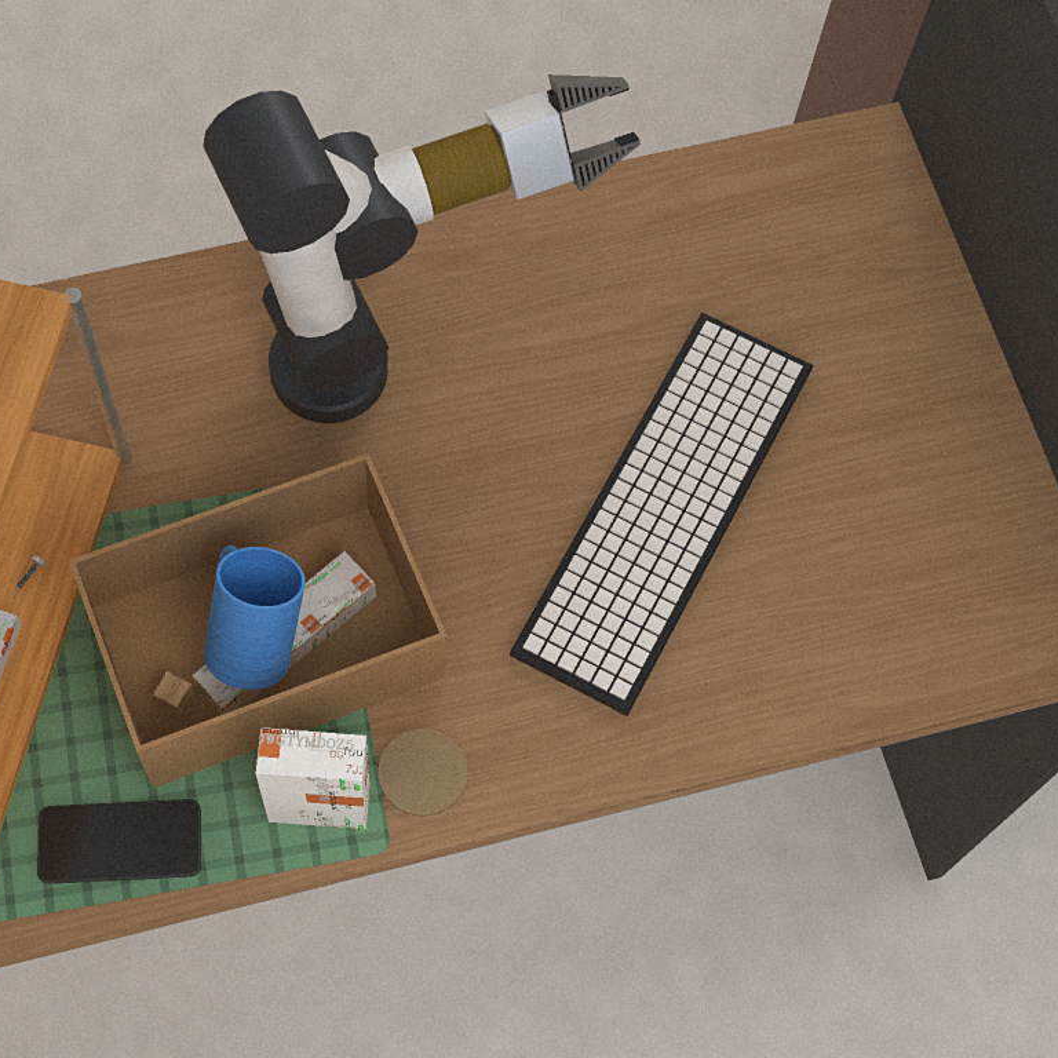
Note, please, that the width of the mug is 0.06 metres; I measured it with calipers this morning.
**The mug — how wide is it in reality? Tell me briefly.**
0.06 metres

